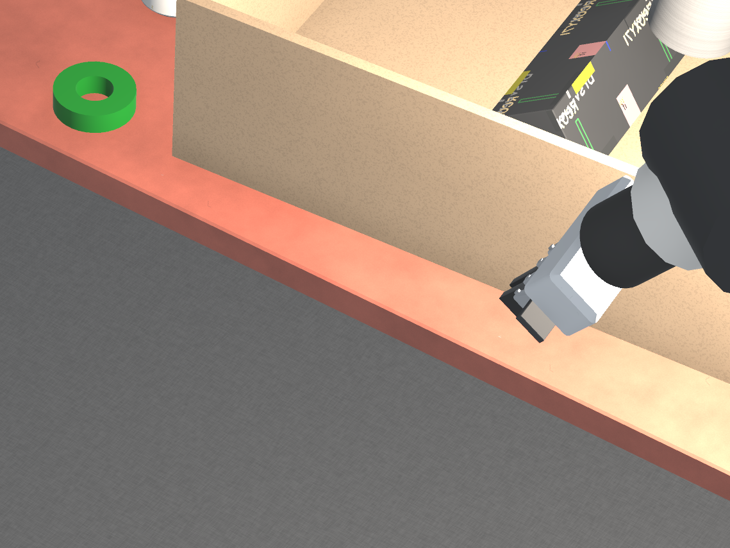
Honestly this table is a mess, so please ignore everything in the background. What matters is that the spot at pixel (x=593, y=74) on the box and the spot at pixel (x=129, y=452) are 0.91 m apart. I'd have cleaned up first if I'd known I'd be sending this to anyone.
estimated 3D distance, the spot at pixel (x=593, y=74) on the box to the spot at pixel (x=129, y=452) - 0.91 m
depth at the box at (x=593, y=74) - 2.95 m
